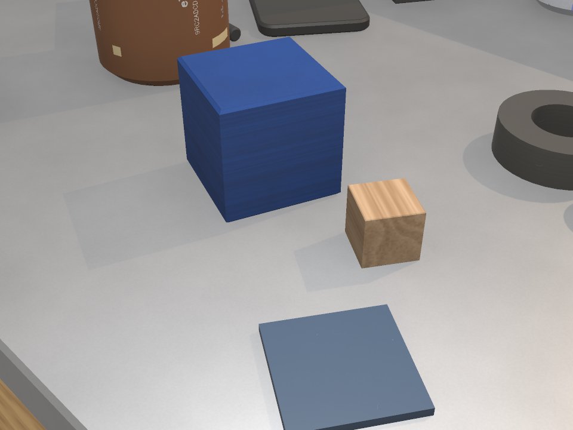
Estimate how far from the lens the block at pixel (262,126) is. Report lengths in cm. 29.2 centimeters
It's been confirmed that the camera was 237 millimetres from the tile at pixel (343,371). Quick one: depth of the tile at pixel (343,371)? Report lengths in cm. 23.7 centimeters
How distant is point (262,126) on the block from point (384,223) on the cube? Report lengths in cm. 6.1 centimeters
